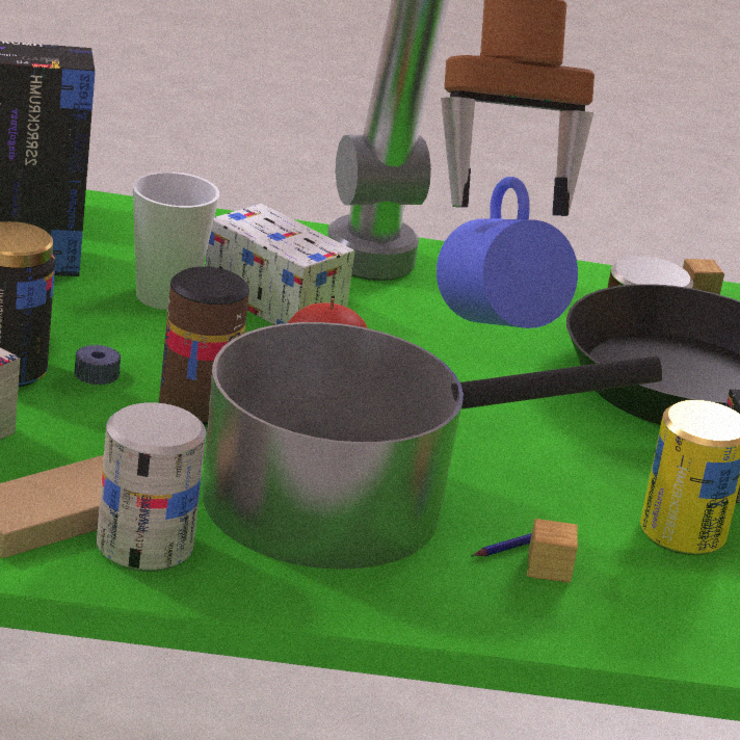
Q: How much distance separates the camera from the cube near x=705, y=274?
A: 2.26 m
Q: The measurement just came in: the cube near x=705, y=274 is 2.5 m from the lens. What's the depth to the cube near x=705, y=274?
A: 2.5 m
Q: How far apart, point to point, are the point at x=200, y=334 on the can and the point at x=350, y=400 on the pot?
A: 0.15 m
